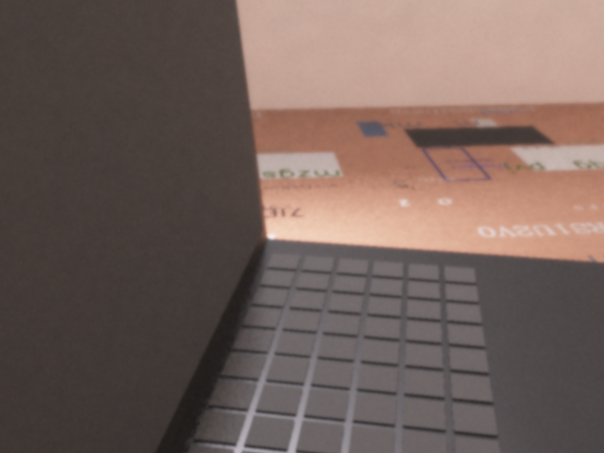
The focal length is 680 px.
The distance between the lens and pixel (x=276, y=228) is 44 centimetres.
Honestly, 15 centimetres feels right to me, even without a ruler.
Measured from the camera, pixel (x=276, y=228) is 44 centimetres away.
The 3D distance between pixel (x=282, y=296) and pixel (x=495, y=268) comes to 12 centimetres.
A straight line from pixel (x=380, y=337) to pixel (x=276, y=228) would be 15 centimetres long.
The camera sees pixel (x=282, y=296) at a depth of 34 centimetres.
